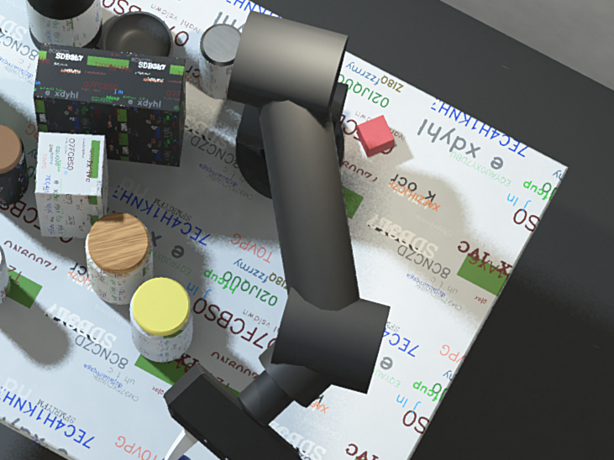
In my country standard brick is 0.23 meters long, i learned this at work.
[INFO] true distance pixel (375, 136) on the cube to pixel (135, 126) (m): 0.3
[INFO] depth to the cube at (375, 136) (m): 4.25
